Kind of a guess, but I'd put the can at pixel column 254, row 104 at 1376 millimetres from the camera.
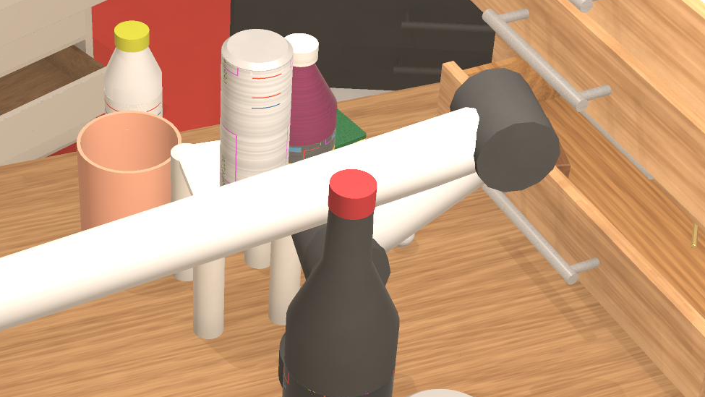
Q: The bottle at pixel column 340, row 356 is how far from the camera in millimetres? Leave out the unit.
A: 1100
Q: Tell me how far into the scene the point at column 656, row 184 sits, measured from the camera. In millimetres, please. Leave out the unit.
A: 1422
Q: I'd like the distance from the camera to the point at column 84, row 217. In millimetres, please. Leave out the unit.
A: 1413
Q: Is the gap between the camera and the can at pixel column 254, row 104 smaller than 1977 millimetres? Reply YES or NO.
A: YES.
